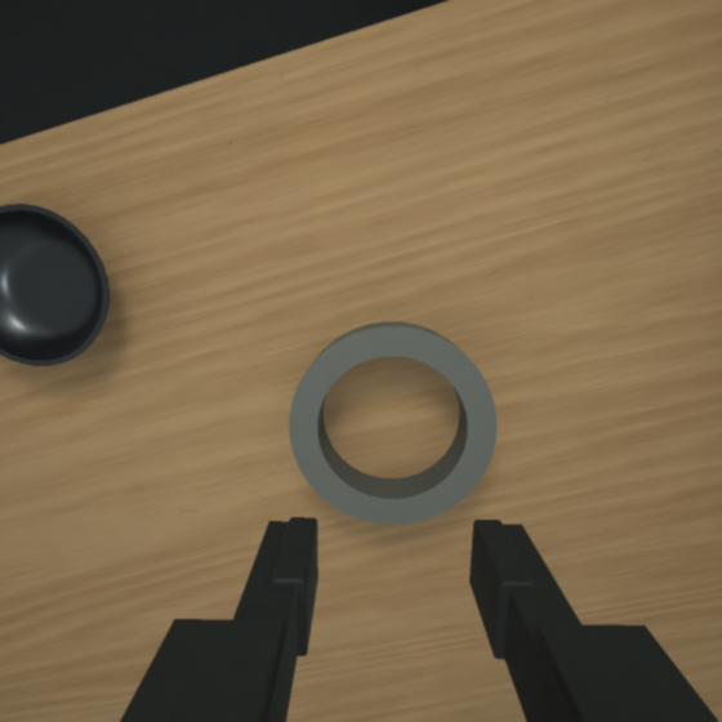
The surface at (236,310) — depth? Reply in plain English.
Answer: Roughly 9.6 inches.
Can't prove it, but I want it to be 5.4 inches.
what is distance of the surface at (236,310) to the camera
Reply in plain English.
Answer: Depth: 9.6 inches.
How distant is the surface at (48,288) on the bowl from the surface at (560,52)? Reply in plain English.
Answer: About 11.2 inches.
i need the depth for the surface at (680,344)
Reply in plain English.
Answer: Depth: 9.3 inches.
